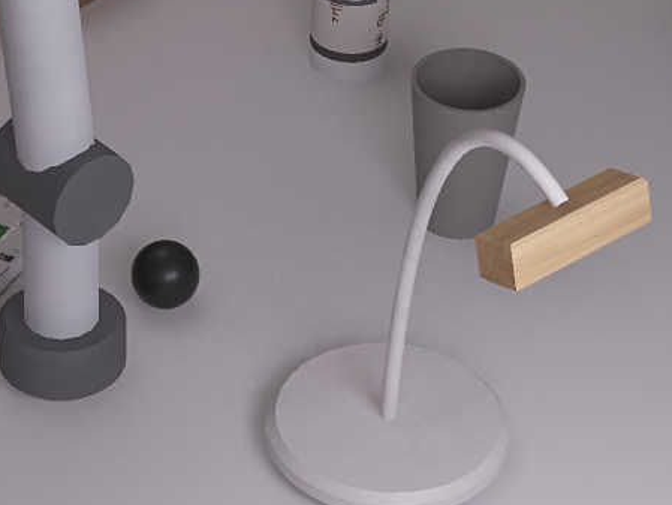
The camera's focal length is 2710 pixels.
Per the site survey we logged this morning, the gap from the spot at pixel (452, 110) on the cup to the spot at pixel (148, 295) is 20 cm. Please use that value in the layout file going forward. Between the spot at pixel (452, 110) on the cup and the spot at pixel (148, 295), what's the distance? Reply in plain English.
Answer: It comes to 20 cm.
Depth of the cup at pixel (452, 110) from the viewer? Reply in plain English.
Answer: The depth is 152 cm.
